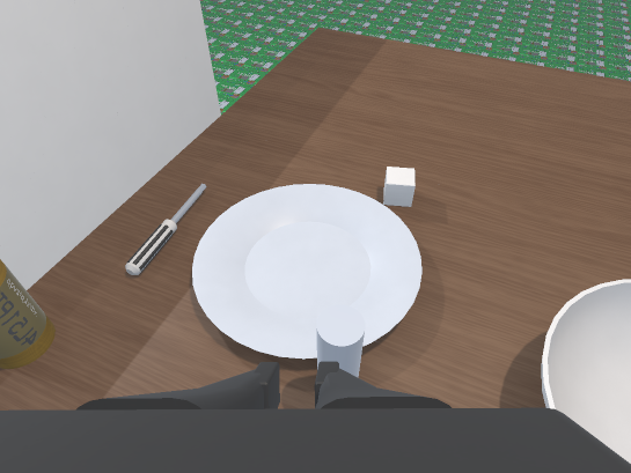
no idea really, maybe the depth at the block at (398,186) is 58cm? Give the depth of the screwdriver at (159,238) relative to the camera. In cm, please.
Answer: 38.6cm.
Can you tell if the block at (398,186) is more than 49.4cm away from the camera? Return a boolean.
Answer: False
